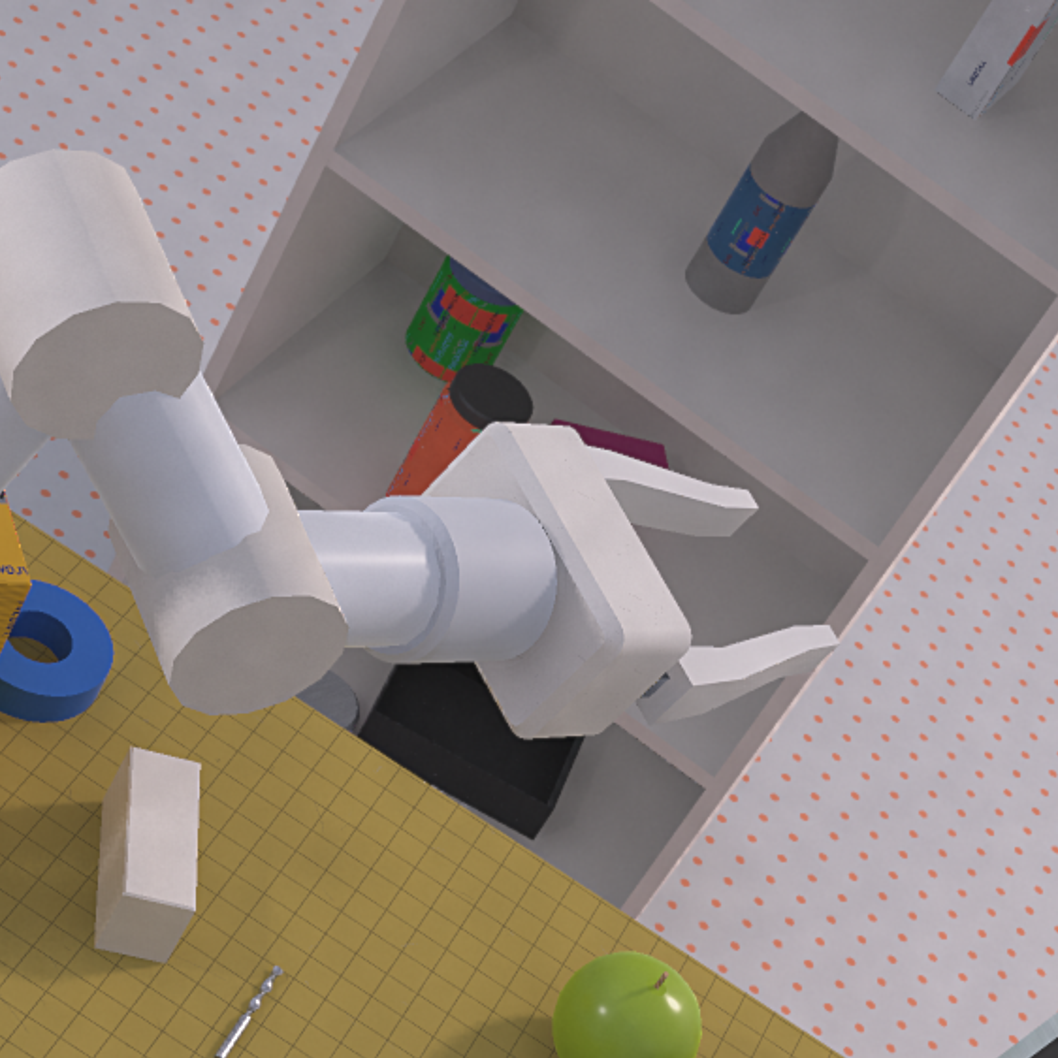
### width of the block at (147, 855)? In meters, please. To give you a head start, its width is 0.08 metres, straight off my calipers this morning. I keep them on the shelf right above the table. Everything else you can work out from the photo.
0.08 metres

